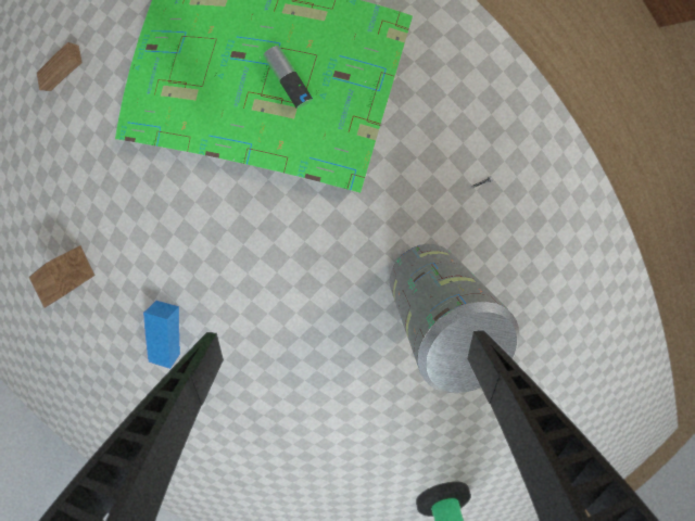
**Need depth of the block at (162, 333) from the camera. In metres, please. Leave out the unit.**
0.272

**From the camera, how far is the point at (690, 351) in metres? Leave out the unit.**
1.205

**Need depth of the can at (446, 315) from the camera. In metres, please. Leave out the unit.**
0.169

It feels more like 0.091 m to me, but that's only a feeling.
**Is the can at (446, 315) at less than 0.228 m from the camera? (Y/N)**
Y

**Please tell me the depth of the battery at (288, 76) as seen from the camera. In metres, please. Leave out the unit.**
0.203

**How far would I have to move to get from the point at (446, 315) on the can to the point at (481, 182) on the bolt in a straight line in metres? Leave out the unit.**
0.145

